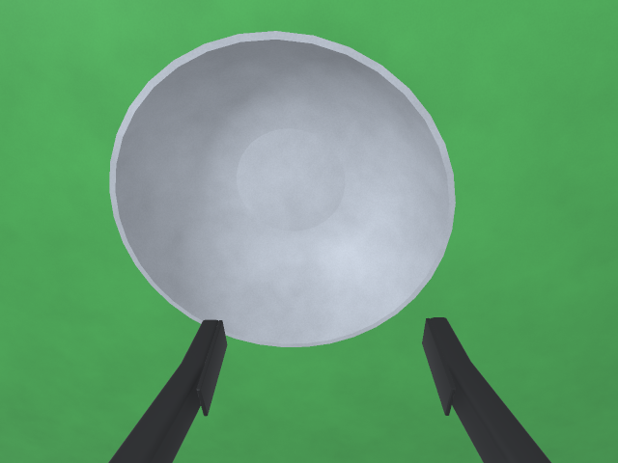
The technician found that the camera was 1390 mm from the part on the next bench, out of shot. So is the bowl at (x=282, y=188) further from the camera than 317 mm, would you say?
no

